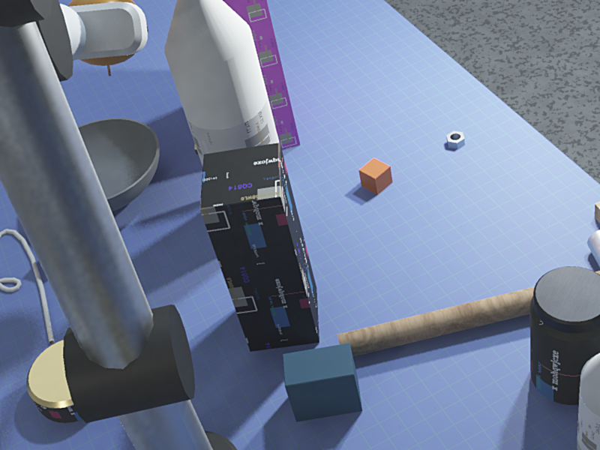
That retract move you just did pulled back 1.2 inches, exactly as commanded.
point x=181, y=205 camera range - 43.9 inches.
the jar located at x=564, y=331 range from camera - 30 inches.
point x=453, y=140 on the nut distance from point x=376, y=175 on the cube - 4.4 inches.
